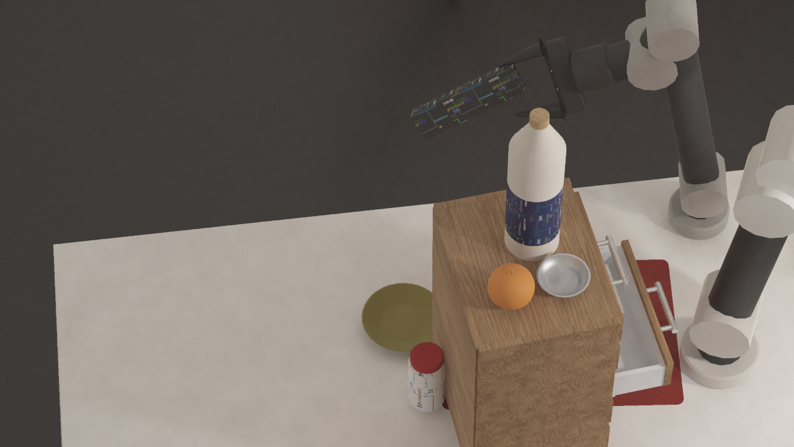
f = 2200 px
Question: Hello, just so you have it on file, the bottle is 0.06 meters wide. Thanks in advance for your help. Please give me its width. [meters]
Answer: 0.06 meters

